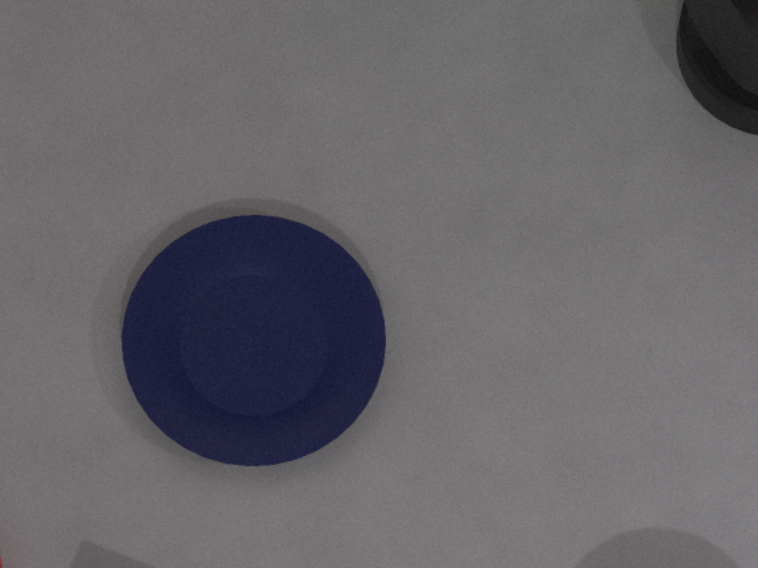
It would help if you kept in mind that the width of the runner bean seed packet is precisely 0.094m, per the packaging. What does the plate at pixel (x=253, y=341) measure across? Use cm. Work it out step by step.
Depth ≈ 251.0 cm
Edges: (122, 340), (385, 340)
Apparent span = 385 - 122 = 263 px
Focal length ≈ 4030 px
Real span = depth · apparent span / focal length = 251.0 · 263 / 4030 = 16.4 cm
